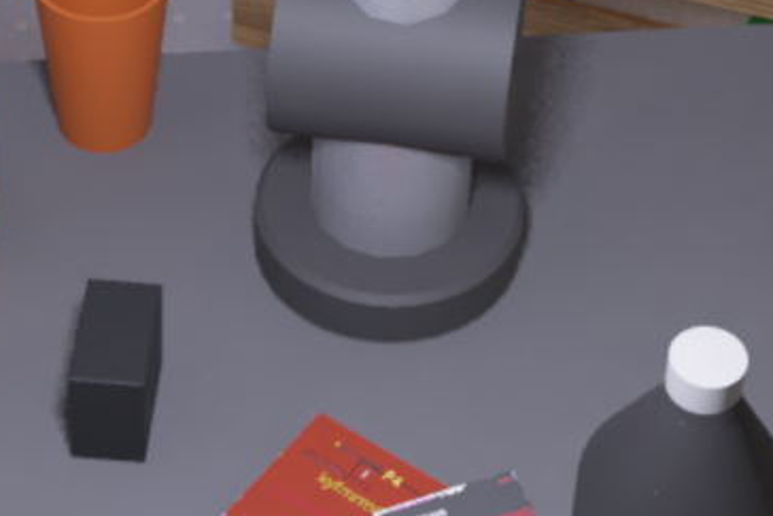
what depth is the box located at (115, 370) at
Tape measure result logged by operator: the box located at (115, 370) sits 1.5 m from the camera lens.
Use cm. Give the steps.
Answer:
Depth = 150.0 cm (from the question)
So the depth is 150.0 cm.
